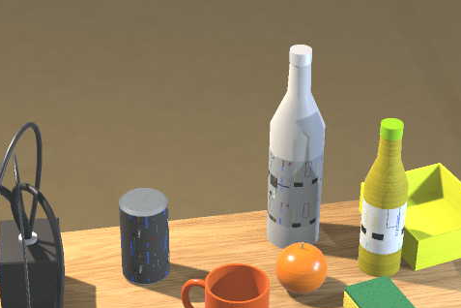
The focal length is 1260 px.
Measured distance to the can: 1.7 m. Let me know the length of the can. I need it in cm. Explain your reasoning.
Depth = 170.0 cm (as stated)
Opposite edges: (143, 188), (145, 284)
Size in pixels = √((145 - 143)² + (284 - 188)²) = 96 px
Actual size = depth × size in pixels / focal length = 170.0 × 96 / 1260 = 13.0 cm
